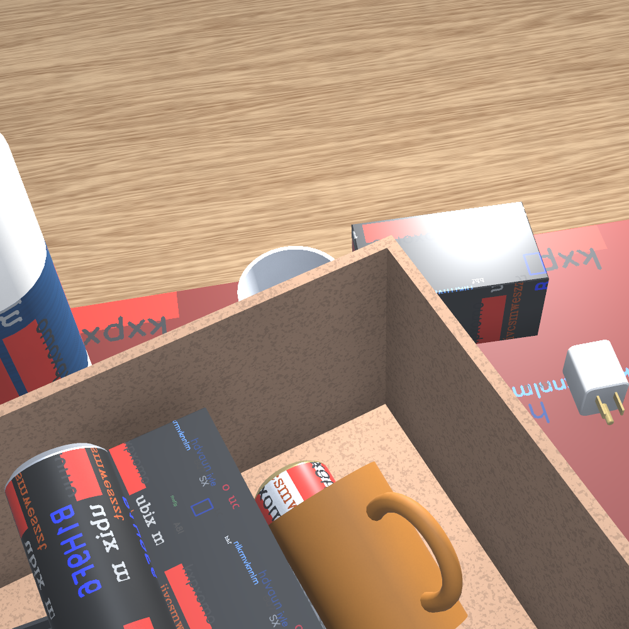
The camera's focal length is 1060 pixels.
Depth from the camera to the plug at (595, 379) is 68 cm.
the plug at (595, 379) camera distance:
68 cm.
